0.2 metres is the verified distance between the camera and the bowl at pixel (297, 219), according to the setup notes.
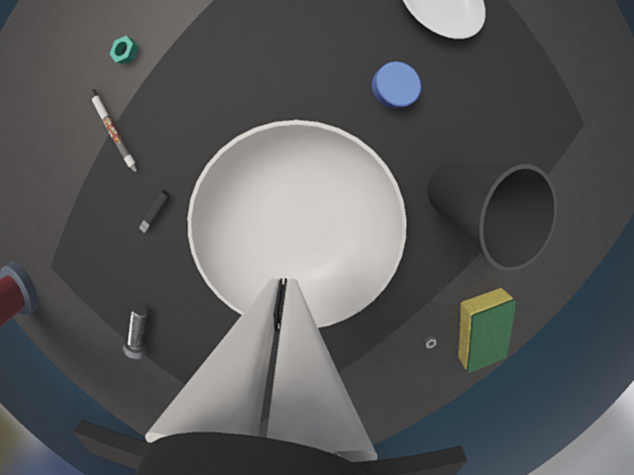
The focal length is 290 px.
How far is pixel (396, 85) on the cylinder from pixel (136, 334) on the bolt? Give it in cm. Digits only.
28.4

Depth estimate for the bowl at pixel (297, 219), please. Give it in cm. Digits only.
20

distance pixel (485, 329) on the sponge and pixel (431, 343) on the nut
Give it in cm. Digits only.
5.4

